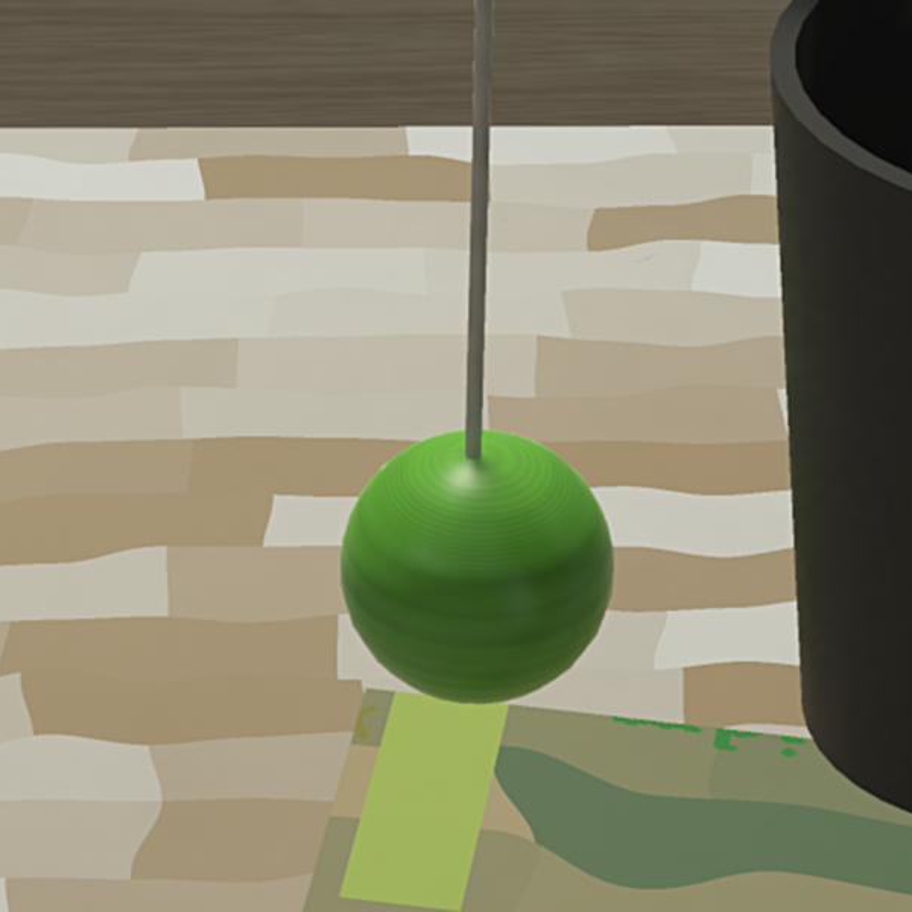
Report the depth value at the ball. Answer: Depth: 545 mm.
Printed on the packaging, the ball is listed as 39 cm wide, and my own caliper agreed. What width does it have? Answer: It looks closer to 39 mm, so I'd double-check that 39 cm.
